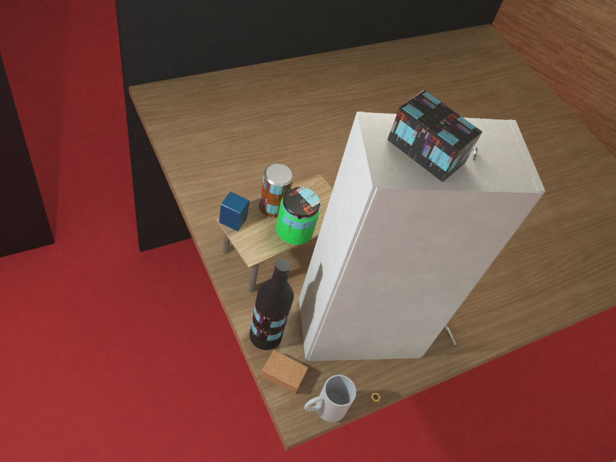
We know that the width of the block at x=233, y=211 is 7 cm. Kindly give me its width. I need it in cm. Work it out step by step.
Actual size = 7.0 cm (as stated)
No estimate is needed, so the answer is 7.0 cm.
